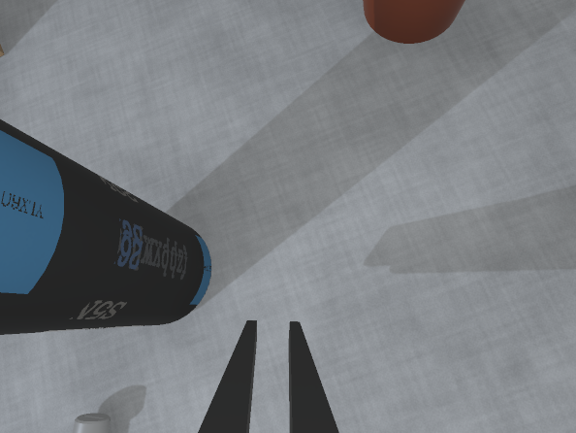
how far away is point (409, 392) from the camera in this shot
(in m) 0.168
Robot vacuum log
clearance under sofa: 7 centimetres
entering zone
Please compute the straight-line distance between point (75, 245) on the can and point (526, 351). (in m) 0.181
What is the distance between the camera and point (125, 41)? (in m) 0.24
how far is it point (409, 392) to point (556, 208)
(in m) 0.111
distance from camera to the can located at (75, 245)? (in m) 0.094
